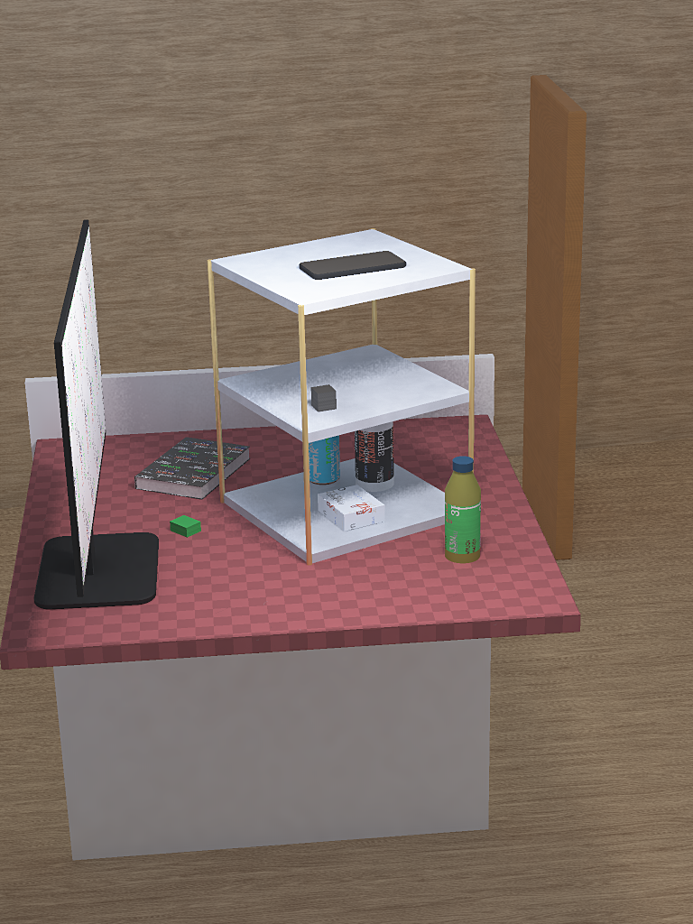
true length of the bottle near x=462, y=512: 0.16 m
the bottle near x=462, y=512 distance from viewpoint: 2.5 m
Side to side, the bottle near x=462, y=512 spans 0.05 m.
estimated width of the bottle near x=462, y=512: 0.05 m
